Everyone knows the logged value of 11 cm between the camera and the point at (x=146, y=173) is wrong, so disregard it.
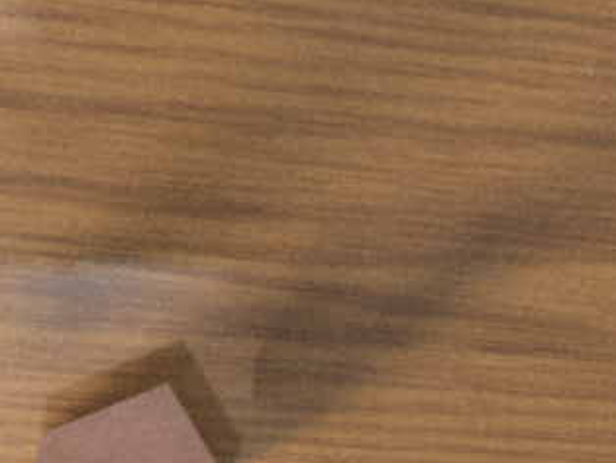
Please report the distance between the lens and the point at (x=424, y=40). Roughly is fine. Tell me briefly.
The point at (x=424, y=40) sits about 14 cm away.

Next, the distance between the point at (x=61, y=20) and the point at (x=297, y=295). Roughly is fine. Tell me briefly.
About 8 cm, straight-line.

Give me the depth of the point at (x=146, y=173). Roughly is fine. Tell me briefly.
Estimated at 14 cm.

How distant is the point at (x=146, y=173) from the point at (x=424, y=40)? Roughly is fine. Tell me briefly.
About 6 cm, straight-line.

